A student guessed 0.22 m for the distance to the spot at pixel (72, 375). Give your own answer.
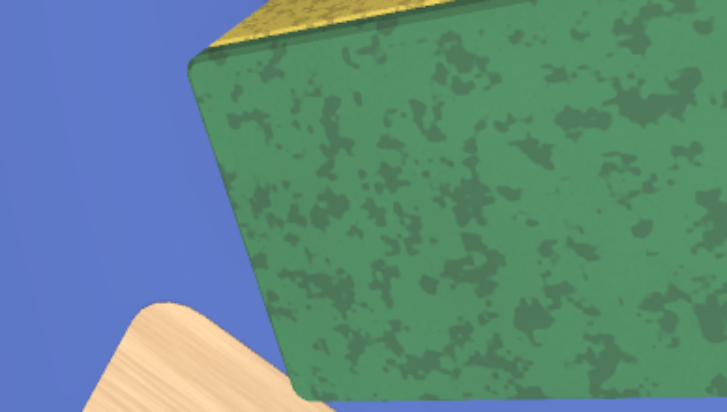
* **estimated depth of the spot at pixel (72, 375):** 0.28 m.
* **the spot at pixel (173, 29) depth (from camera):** 0.23 m.
